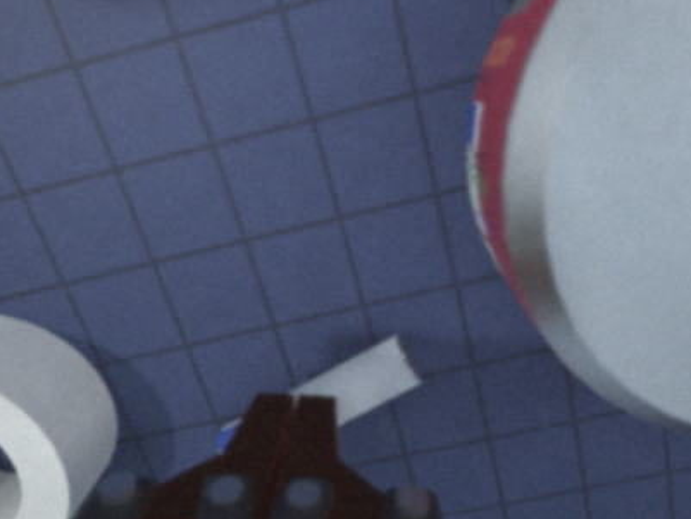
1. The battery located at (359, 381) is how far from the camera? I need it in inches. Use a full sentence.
The z-distance from the camera to the battery located at (359, 381) is 4in.
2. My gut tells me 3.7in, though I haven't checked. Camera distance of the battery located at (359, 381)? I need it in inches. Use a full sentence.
Seen from the camera, the battery located at (359, 381) lies at a depth of 4in.
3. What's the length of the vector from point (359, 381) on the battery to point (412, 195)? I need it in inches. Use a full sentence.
Taking depth into account, point (359, 381) on the battery and point (412, 195) are 1.5in apart.
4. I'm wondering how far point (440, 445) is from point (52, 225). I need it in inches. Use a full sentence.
The direct distance between point (52, 225) and point (440, 445) works out to 3.7in.
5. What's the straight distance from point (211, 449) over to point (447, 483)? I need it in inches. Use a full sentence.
The direct distance between point (211, 449) and point (447, 483) works out to 2.2in.
